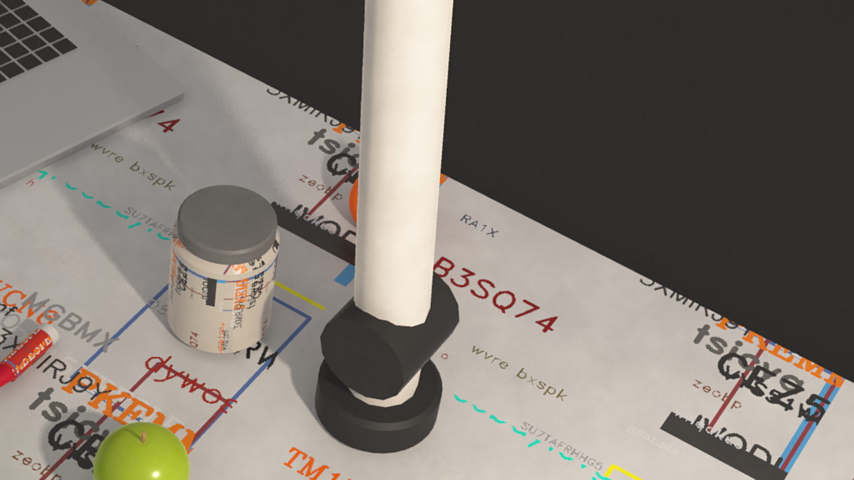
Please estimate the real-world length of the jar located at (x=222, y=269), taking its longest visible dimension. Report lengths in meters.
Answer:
about 0.13 m
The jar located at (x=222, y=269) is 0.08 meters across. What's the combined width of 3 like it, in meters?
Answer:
0.24 m
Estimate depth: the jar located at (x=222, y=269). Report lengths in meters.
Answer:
about 1.46 m
